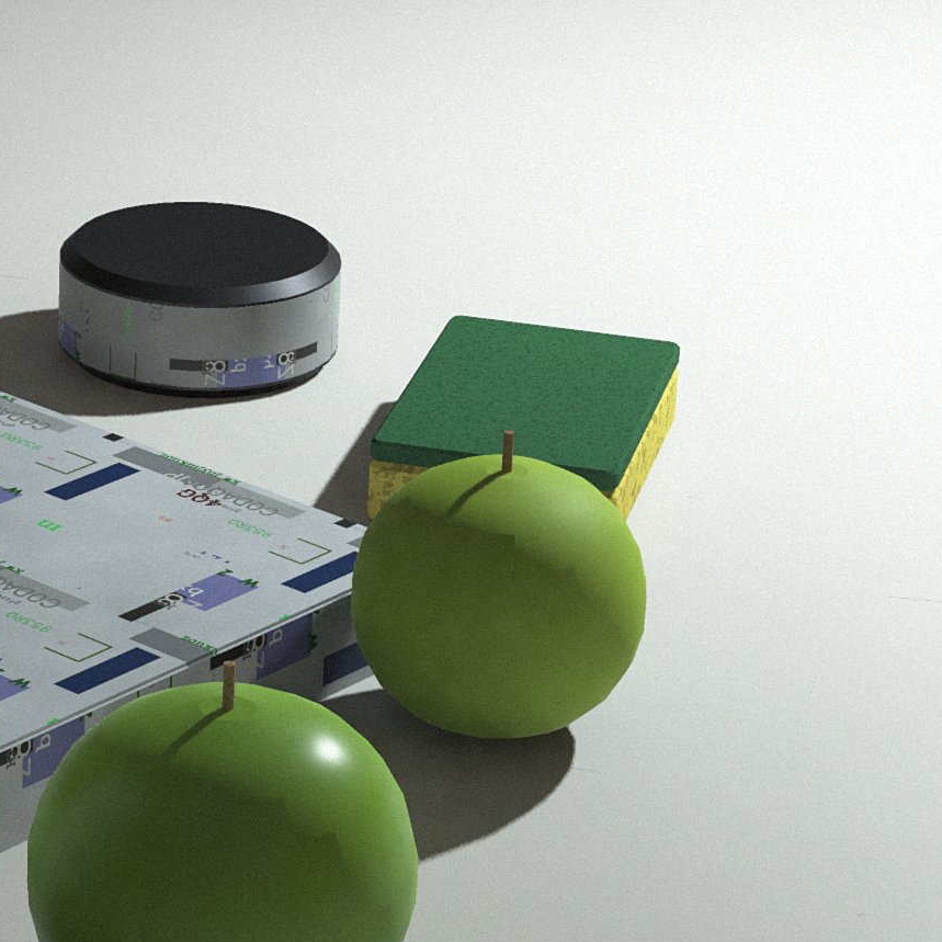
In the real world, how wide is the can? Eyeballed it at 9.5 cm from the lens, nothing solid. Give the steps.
Distance from the camera ~ 123.8 cm
Endpoints: (60, 297), (339, 302)
Size in the image = sqrt((339 - 60)**2 + (302 - 297)**2) = 279 px
Focal length ~ 4140 px
Real size = distance from the camera * size in the image / focal length = 123.8 * 279 / 4140 = 8.3 cm
